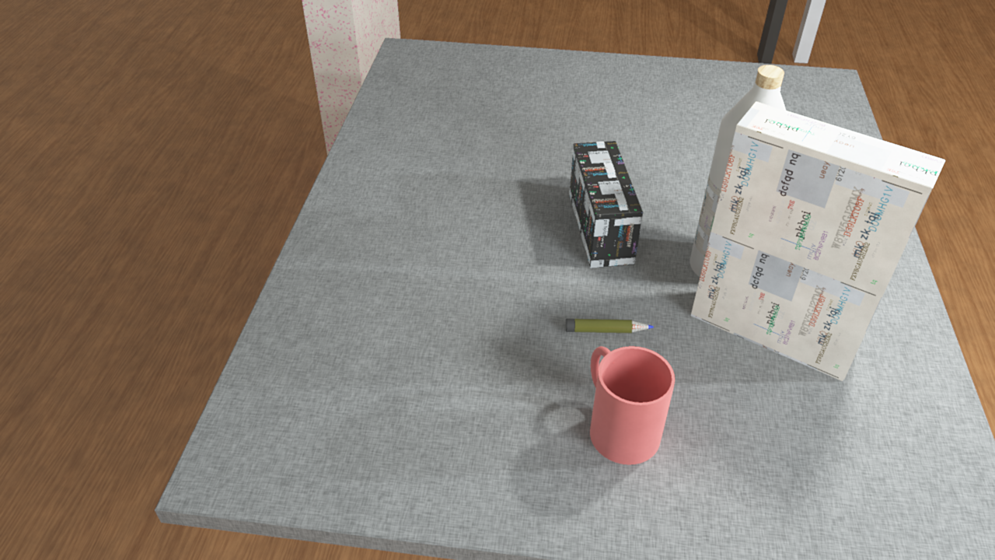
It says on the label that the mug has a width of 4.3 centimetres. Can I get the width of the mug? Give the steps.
Actual size ≈ 4.3 cm (given)
So the width is 4.3 cm.
